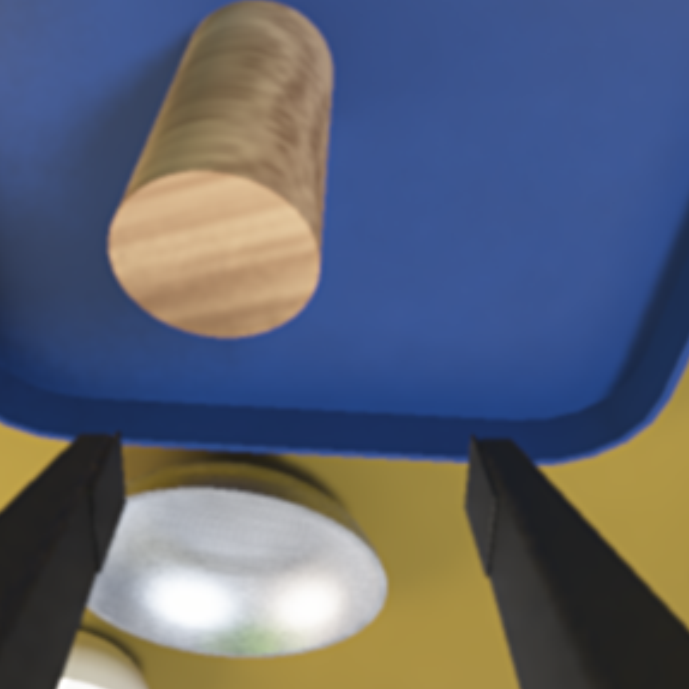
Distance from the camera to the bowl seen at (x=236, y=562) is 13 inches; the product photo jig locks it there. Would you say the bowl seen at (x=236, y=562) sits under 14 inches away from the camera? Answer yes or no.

yes

